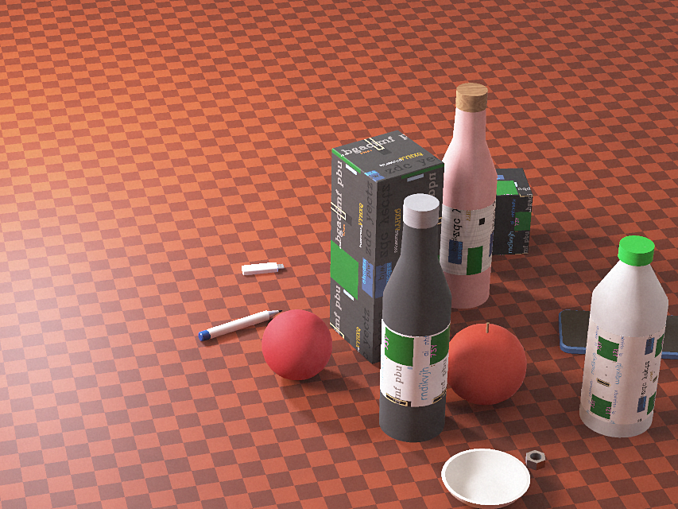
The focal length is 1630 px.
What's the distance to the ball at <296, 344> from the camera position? 1.5 m.
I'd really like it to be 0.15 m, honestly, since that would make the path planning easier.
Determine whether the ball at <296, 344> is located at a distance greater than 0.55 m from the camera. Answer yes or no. Yes.
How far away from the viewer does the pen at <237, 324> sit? 1.61 m.
